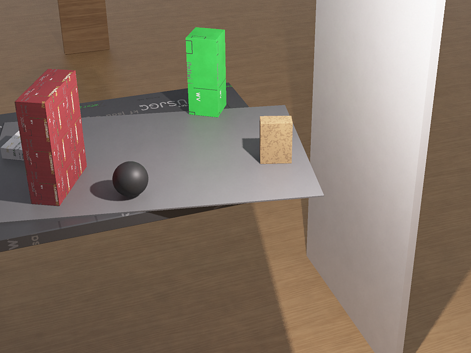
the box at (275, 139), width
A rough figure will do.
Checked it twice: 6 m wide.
It looks closer to 6 cm, so I'd double-check that 6 m.
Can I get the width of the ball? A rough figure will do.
6 cm.
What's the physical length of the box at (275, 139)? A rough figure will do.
10 cm.
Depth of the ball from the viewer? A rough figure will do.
138 cm.
